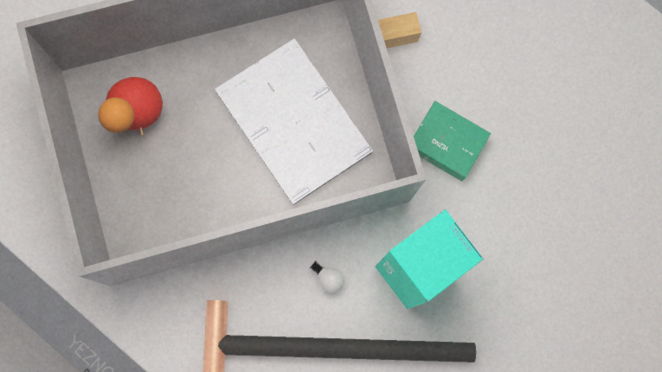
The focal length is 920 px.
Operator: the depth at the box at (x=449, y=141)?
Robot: 1194 mm
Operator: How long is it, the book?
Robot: 183 mm
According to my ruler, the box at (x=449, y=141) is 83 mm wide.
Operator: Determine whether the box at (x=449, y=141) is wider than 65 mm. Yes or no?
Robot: Yes
